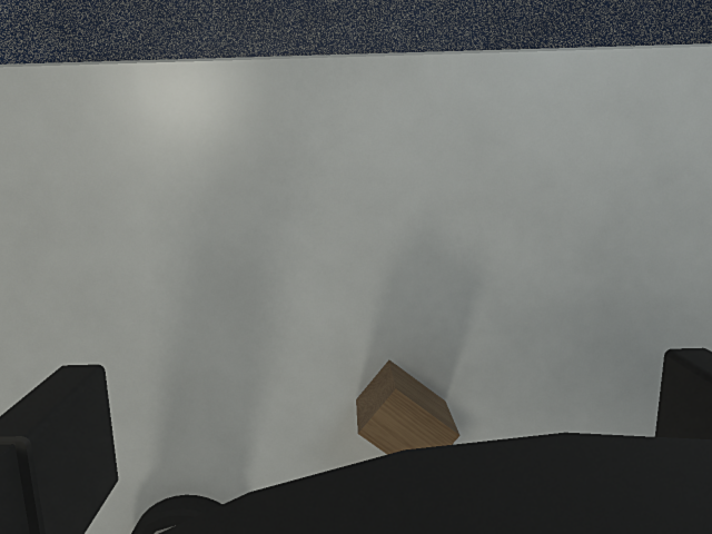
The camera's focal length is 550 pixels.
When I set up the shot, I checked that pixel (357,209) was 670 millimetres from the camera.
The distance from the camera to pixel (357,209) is 670 millimetres.
